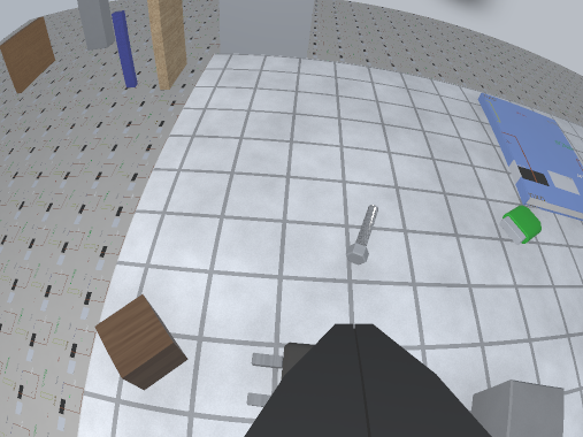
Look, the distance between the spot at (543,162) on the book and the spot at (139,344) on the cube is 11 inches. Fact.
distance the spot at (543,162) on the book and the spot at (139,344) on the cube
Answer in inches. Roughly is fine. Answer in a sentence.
The spot at (543,162) on the book and the spot at (139,344) on the cube are 11 inches apart.

